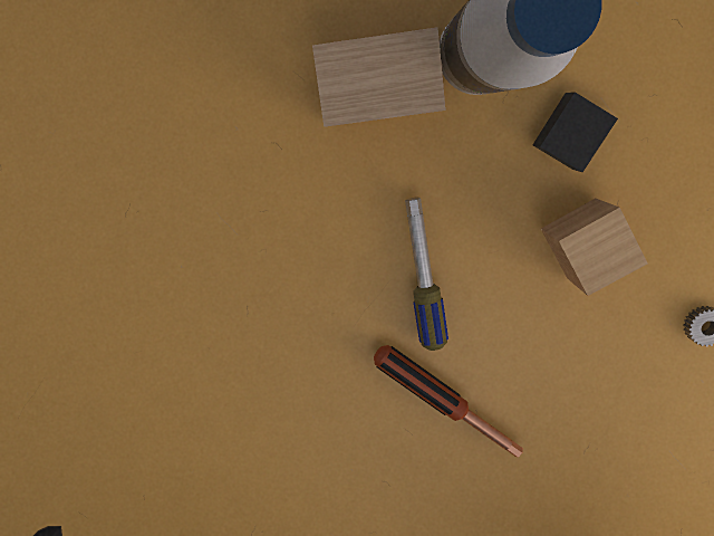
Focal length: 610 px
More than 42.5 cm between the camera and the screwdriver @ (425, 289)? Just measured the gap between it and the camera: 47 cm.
Yes
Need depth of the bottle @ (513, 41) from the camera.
About 28.3 cm
